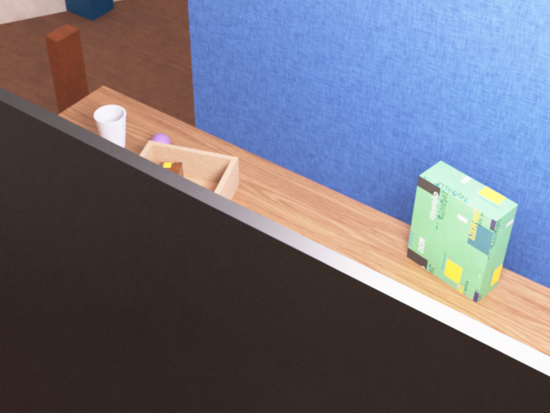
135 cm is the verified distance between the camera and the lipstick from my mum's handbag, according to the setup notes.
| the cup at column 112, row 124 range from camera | 191 cm. |
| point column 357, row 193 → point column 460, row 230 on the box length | 78 cm. |
